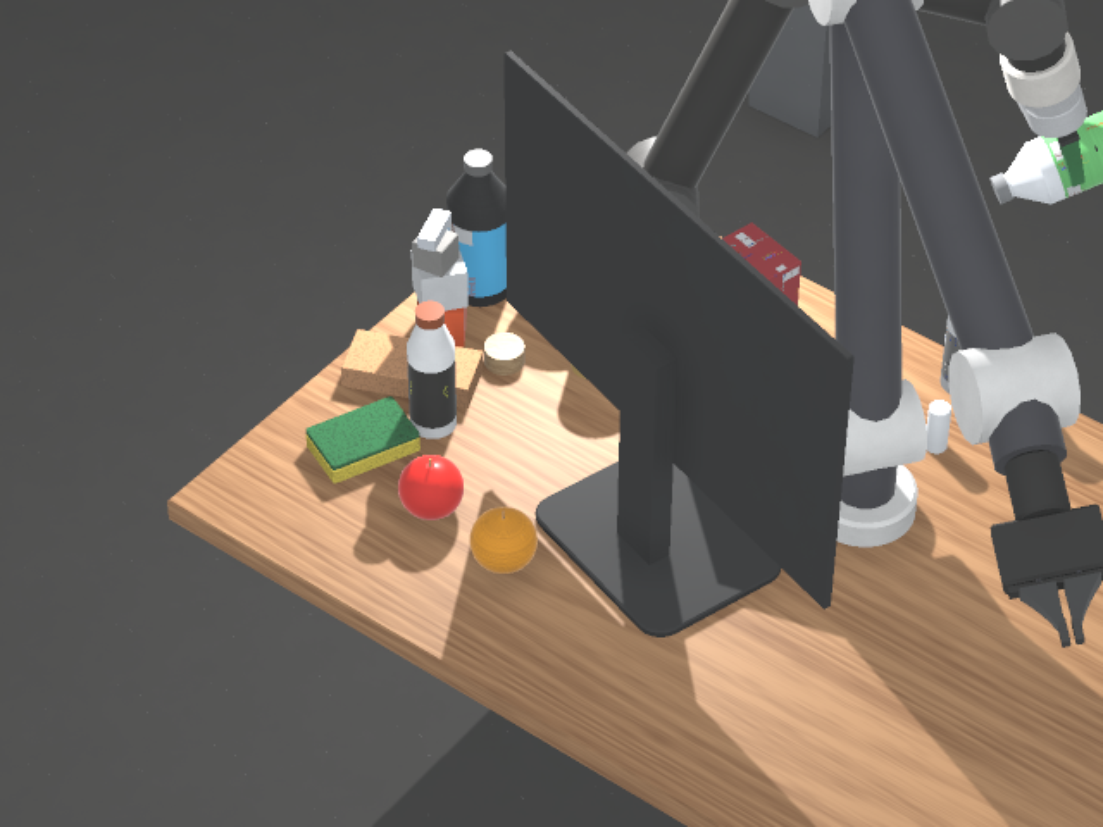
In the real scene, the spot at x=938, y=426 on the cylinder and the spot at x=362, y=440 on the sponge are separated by 1.9 ft, point to point.
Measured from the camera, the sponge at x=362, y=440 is 10.7 ft away.
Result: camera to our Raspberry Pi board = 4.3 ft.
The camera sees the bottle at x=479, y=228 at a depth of 11.1 ft.
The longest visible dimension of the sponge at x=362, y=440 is 0.3 ft.
